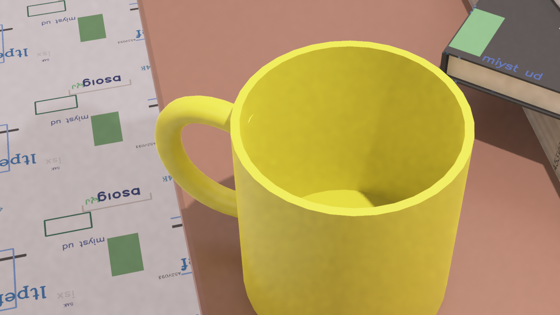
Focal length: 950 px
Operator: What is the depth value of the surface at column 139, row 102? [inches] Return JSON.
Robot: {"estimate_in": 65.9}
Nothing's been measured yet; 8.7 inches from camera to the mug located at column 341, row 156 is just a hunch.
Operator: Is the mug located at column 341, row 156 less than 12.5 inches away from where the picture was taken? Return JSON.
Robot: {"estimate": false}
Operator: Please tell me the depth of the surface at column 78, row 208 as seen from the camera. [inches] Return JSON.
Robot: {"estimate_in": 59.7}
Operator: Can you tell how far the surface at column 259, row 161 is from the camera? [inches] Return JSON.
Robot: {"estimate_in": 13.9}
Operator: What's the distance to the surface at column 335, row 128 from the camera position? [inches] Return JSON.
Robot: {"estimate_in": 14.4}
